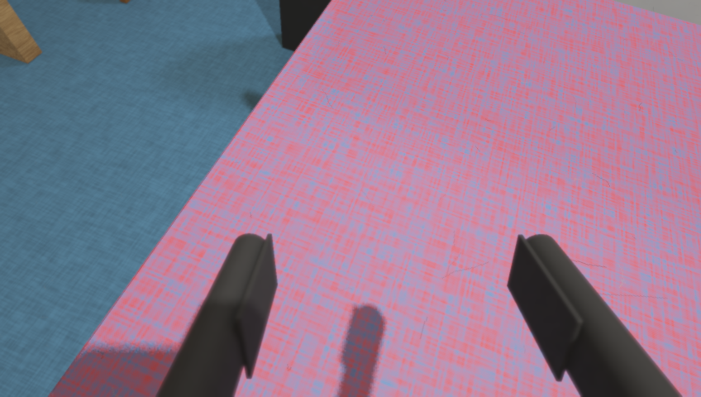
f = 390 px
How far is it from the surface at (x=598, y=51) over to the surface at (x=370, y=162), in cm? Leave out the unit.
24.3

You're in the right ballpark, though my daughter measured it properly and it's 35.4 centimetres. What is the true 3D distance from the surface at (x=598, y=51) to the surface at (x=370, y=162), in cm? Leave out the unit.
35.4

